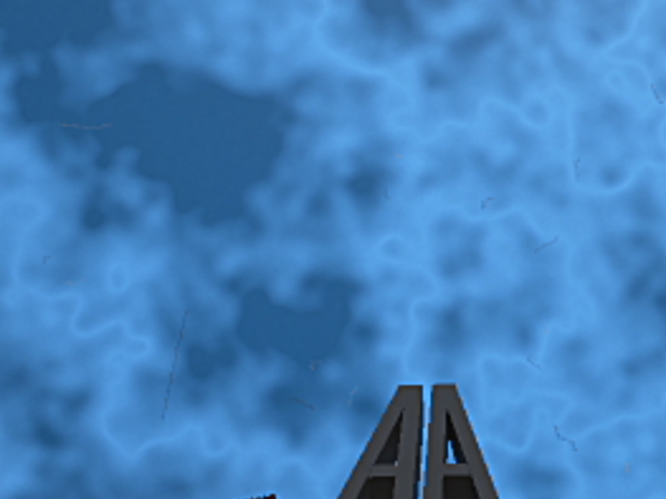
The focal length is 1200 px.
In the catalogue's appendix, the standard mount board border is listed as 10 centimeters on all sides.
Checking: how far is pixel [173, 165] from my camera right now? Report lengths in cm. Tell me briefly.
Close to 22 centimeters.
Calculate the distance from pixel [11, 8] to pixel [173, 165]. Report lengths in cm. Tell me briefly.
approx 4 centimeters
